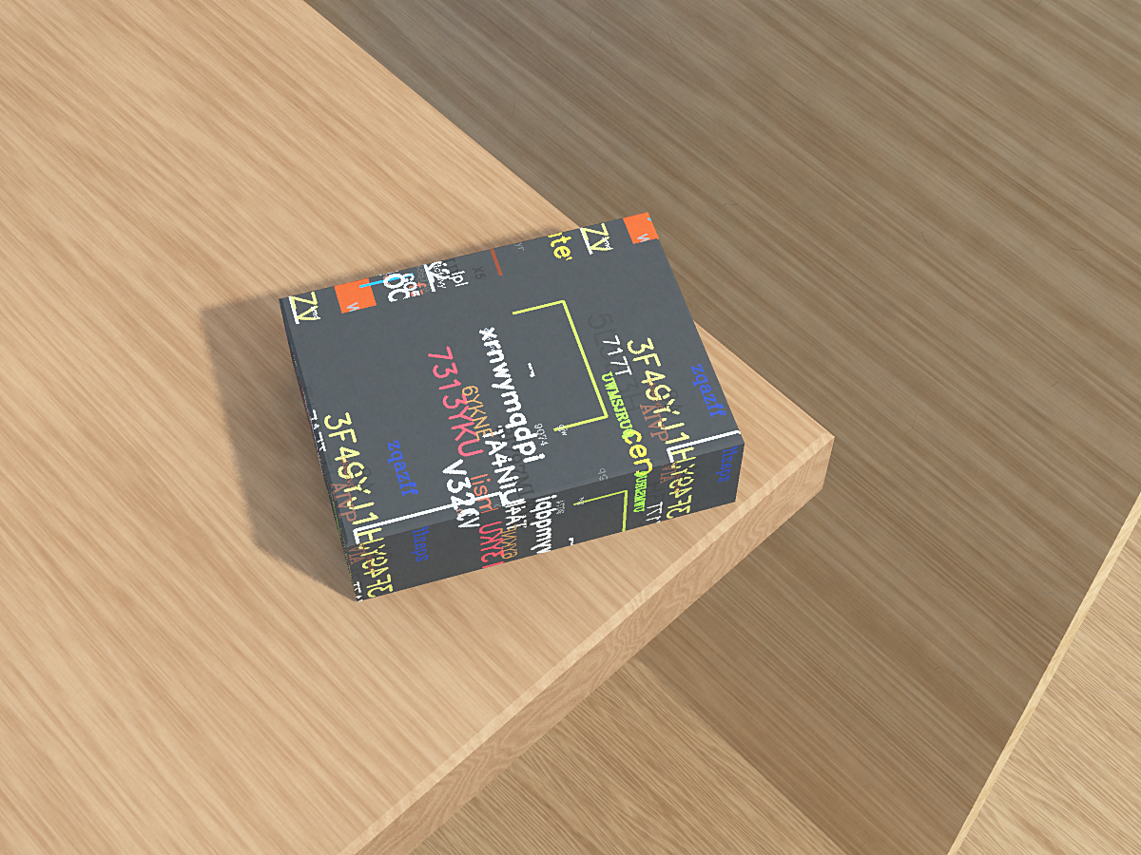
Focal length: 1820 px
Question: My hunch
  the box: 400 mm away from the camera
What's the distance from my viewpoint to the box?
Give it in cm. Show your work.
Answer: Physical size: about 9.5 cm
Opposite edges: (316, 450), (703, 348)
Size in the image = sqrt((703 - 316)^2 + (450 - 348)^2) = 400 px
Depth = focal length * physical size / size in the image = 1820 * 9.5 / 400 = 43.2 cm
